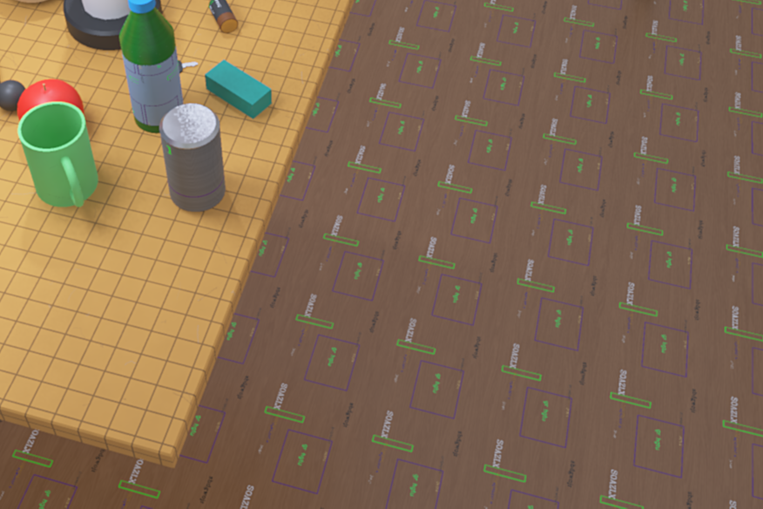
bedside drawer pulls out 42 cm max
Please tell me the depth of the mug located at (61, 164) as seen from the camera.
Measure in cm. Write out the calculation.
Physical span ~ 12.2 cm
Edge pixels: (44, 104), (75, 206)
Span in the image = sqrt((75 - 44)**2 + (206 - 104)**2) = 107 px
Focal length ~ 1040 px
Distance = focal length * physical span / span in the image = 1040 * 12.2 / 107 = 118.6 cm
